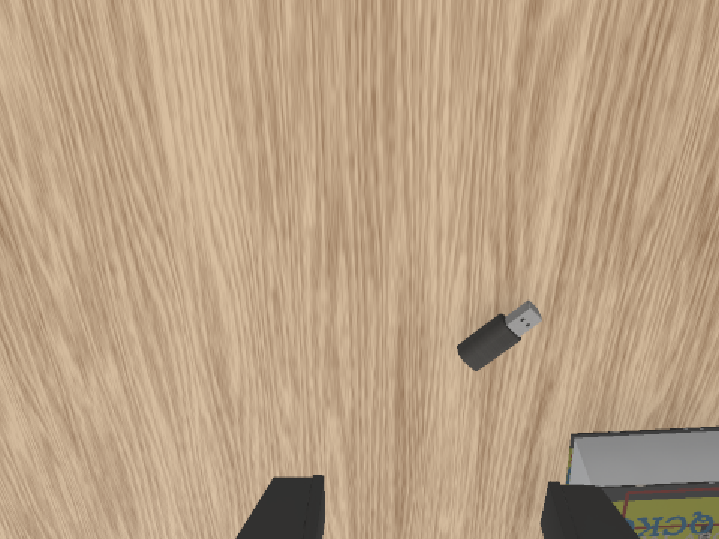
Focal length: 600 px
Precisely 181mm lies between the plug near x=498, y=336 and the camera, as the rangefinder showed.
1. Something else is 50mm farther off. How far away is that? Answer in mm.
That would be 231mm.
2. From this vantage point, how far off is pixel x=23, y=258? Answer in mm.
The camera is 184mm from pixel x=23, y=258.
